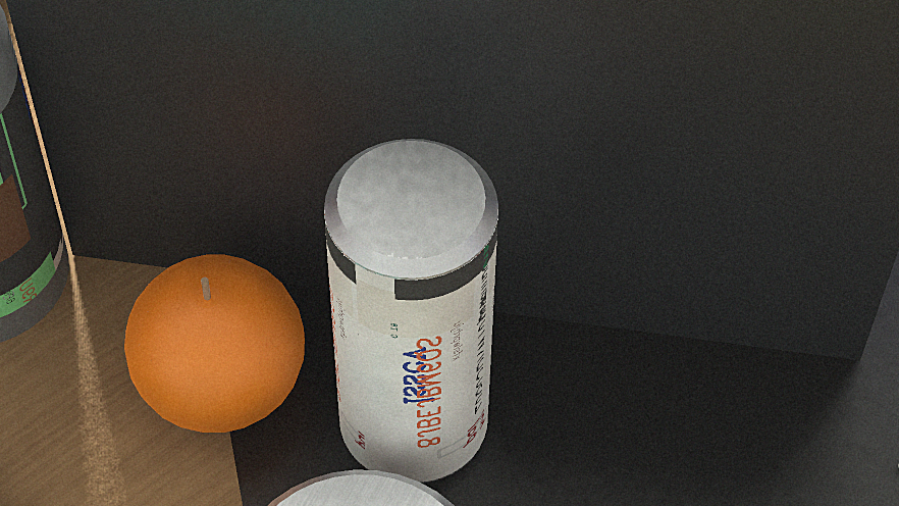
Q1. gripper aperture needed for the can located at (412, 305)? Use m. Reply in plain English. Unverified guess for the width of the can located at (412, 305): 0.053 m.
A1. About 0.051 m across.

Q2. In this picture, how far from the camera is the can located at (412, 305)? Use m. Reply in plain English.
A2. That's 0.562 m.

